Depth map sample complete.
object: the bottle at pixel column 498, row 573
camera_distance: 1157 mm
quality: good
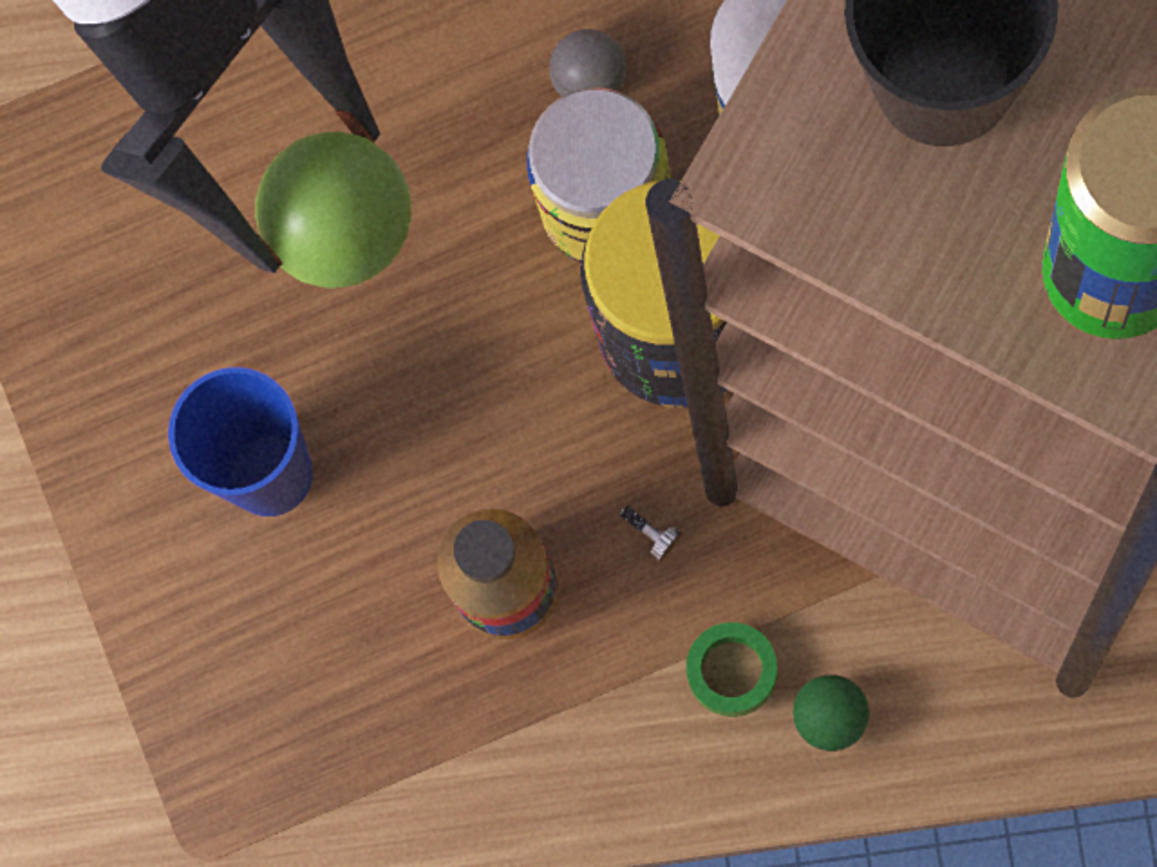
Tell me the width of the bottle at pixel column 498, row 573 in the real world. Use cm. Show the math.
Depth = 115.7 cm (as stated)
Endpoints: (450, 597), (544, 551)
Size in the image = √((544 − 450)² + (597 − 551)²) = 105 px
Focal length ≈ 3170 px
Actual size = depth × size in the image ÷ focal length = 115.7 × 105 ÷ 3170 = 3.8 cm
